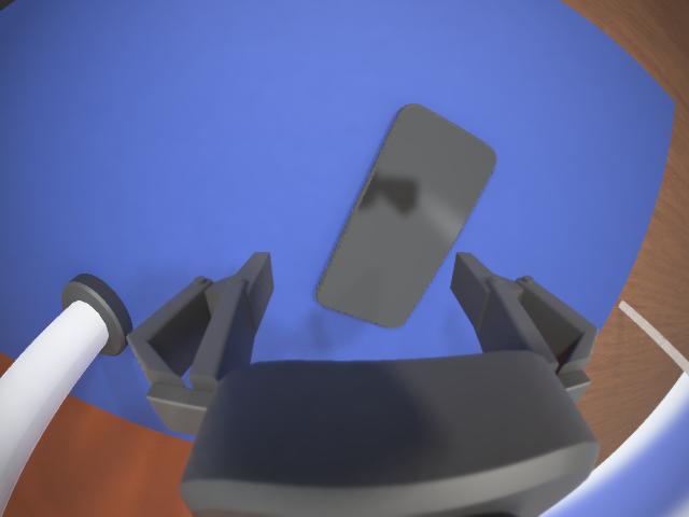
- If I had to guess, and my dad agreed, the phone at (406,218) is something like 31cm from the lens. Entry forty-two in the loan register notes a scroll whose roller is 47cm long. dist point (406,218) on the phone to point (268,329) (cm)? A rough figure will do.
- I get 14cm.
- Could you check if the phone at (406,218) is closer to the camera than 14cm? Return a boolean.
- false
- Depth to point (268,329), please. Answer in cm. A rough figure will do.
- Maybe 23cm.
